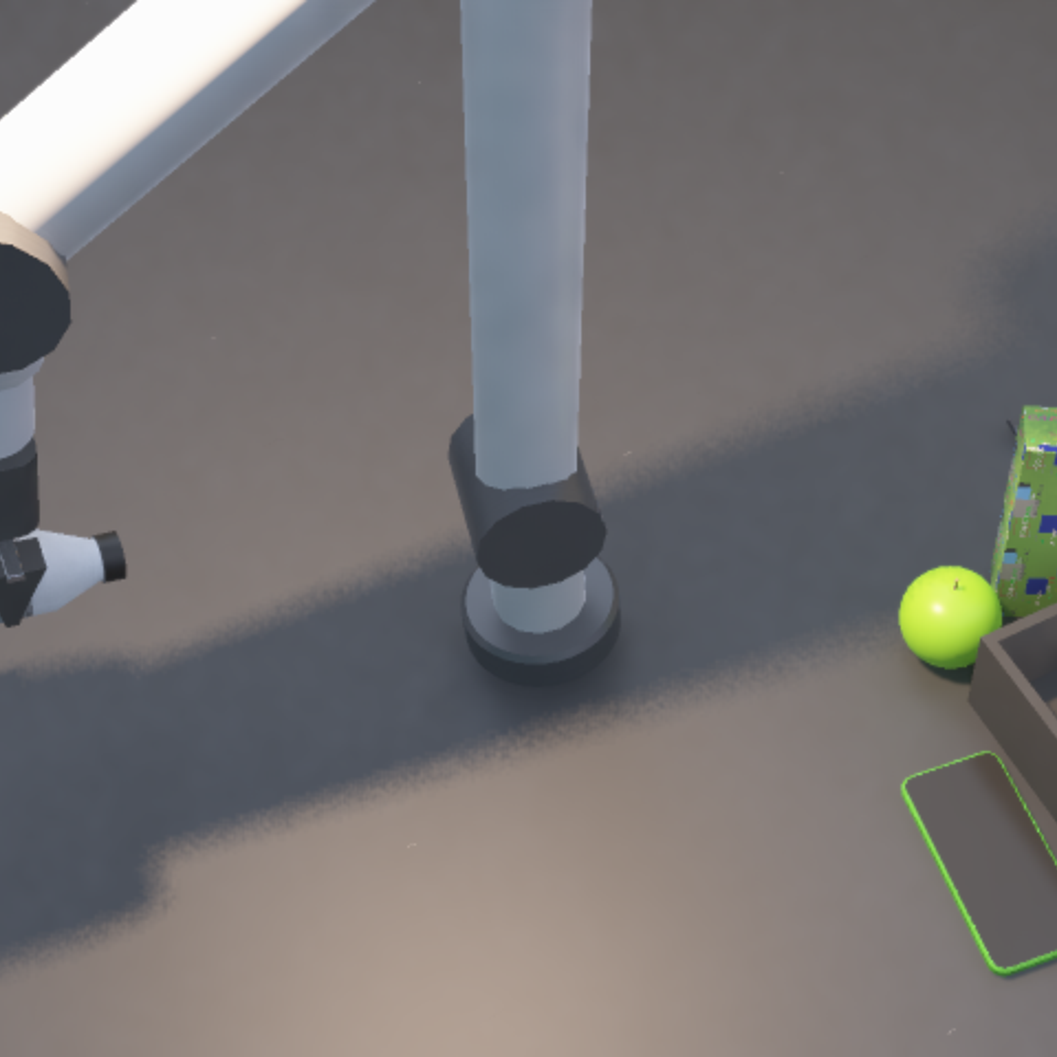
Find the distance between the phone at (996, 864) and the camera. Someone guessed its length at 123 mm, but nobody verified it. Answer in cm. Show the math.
True size ≈ 14.5 cm
Endpoints: (948, 764), (1047, 961)
Size in pixels = √((1047 - 948)² + (961 - 764)²) = 220 px
Focal length ≈ 1730 px
Distance from the camera = focal length × true size / size in pixels = 1730 × 14.5 / 220 = 114.0 cm
